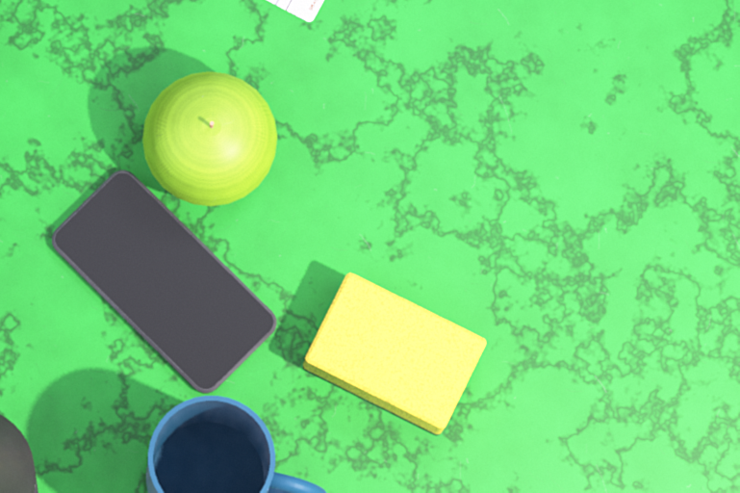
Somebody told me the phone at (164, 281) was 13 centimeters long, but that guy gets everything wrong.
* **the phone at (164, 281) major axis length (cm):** 14
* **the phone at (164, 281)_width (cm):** 7
